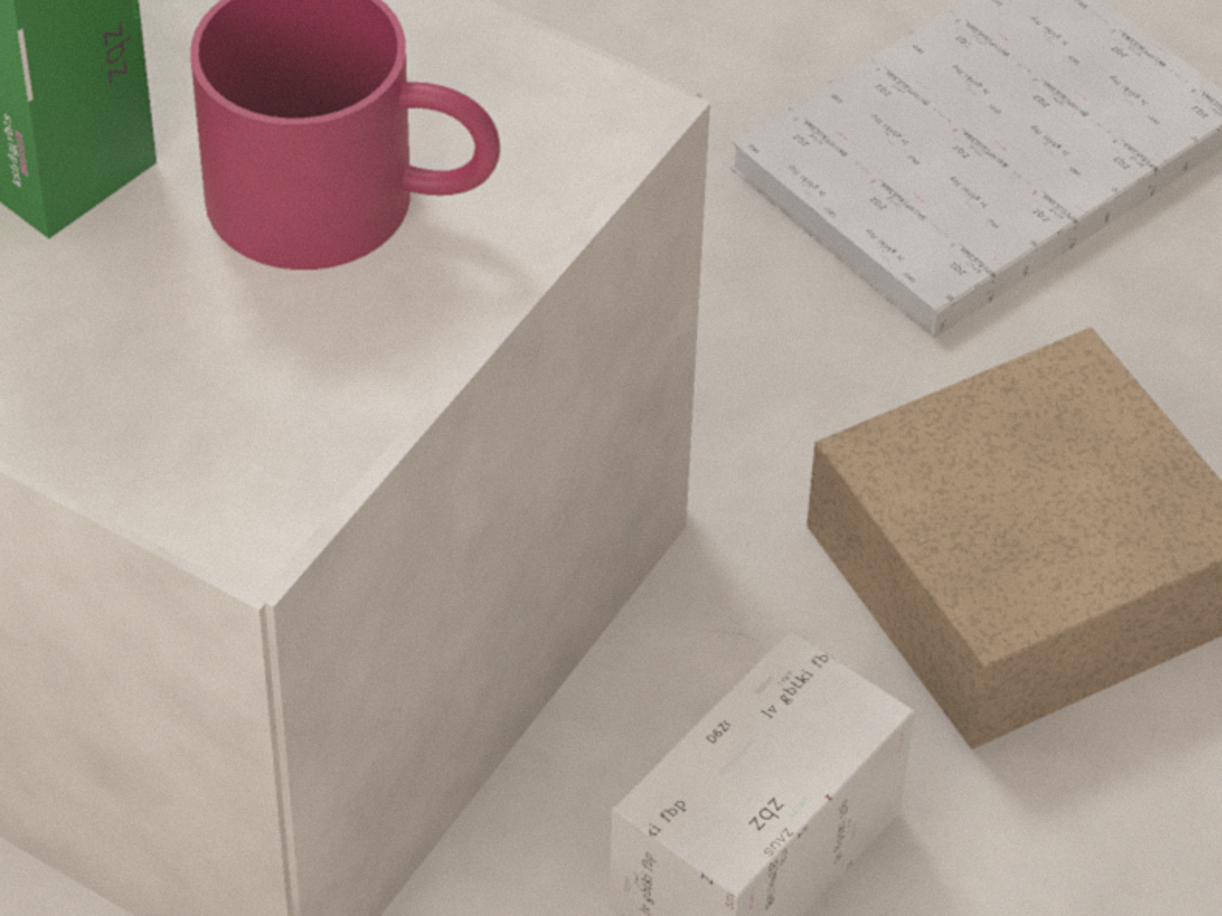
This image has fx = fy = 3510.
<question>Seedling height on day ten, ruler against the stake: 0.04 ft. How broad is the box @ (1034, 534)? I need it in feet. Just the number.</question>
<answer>0.5</answer>
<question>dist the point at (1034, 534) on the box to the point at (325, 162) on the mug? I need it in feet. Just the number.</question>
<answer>1.3</answer>
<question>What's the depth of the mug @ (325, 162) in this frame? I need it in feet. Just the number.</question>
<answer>4.2</answer>
